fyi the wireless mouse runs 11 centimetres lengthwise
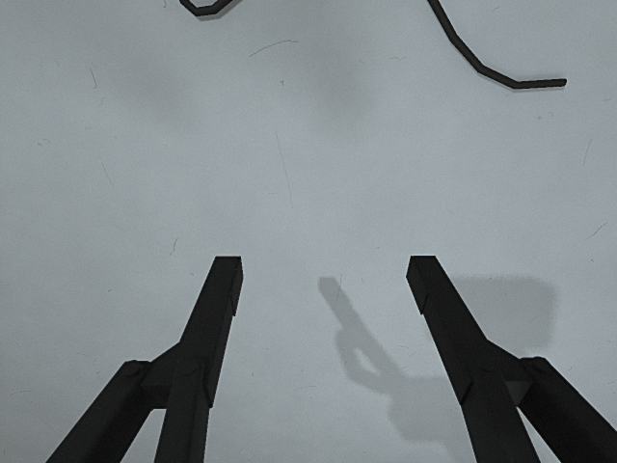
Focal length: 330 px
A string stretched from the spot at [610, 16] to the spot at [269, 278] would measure 24.1 centimetres.
